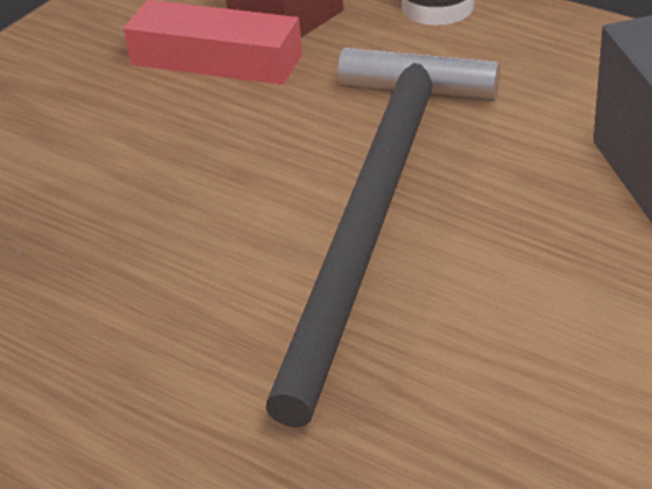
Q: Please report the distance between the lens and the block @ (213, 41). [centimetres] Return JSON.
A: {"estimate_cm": 88}
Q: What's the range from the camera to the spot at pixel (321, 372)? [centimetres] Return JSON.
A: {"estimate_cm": 65}
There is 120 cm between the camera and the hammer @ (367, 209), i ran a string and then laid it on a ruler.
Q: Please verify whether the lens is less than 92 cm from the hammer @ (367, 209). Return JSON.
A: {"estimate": false}
